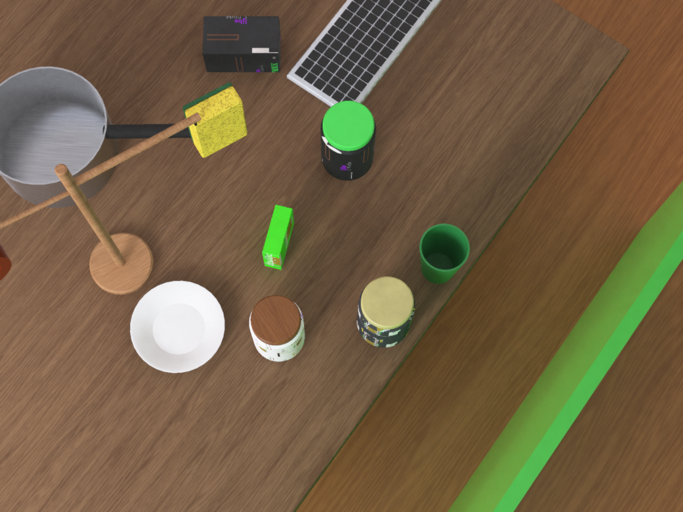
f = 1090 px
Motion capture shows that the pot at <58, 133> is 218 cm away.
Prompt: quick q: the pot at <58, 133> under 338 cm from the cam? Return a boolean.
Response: true

